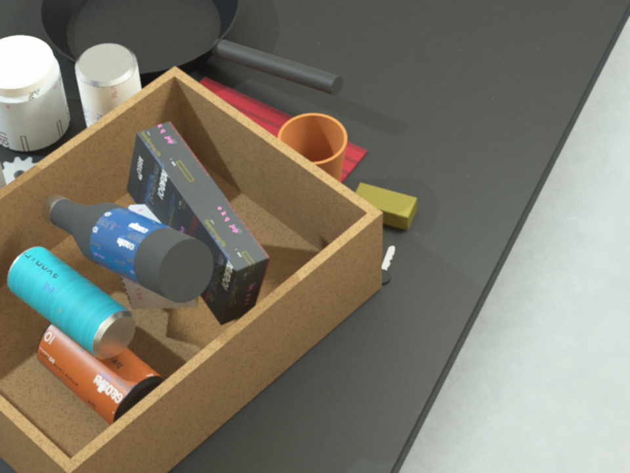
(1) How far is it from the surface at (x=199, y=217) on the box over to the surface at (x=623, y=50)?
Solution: approximately 1.44m
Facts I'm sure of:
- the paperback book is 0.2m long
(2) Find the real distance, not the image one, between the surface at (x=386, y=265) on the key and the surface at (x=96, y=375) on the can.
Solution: approximately 0.34m
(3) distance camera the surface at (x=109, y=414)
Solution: approximately 1.42m
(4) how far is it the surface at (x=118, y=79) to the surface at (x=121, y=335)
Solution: approximately 0.32m
